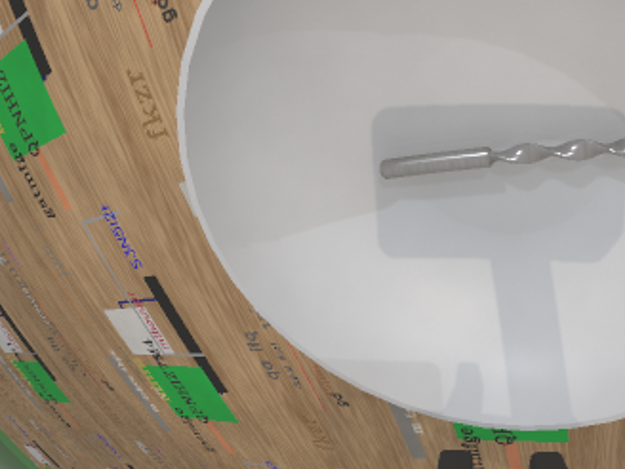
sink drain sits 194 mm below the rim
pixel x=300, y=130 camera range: 195 mm.
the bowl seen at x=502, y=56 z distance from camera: 161 mm.
